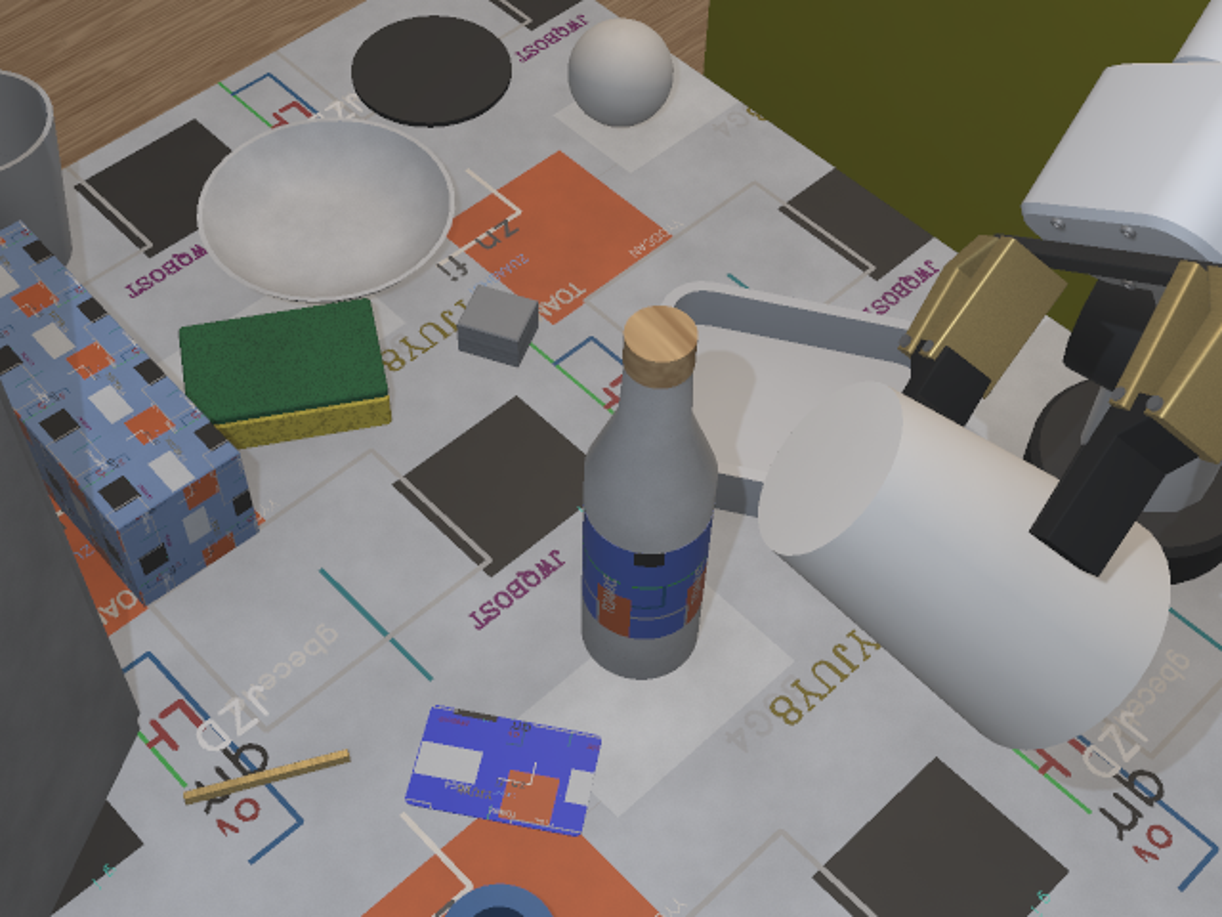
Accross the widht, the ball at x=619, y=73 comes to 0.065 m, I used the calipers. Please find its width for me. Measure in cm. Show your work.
Physical size ≈ 6.5 cm (as stated)
Answer: 6.5 cm
